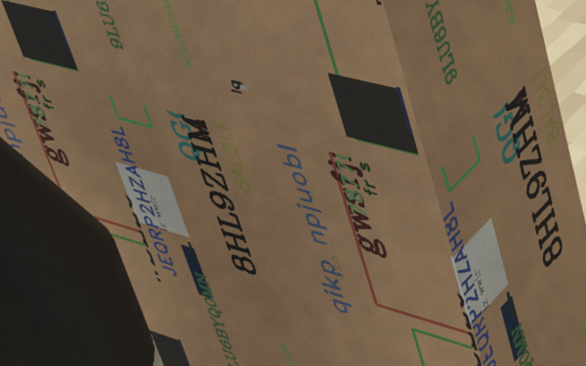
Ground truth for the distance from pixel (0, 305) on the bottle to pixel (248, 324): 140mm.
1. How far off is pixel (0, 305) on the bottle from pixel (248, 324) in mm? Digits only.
140
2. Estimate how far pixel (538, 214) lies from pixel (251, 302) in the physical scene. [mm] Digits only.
123
